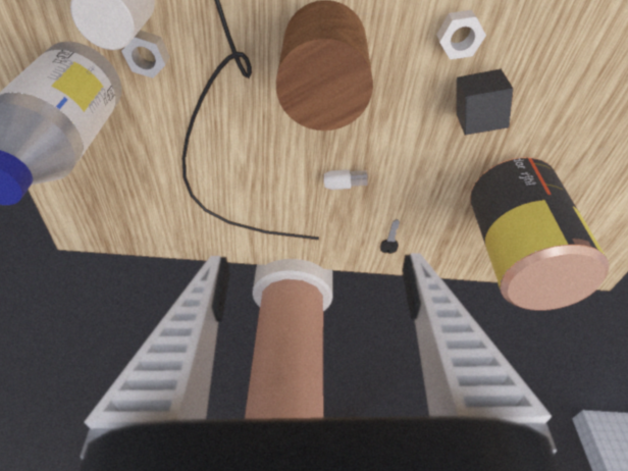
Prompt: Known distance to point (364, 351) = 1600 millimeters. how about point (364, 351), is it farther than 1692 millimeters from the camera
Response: no

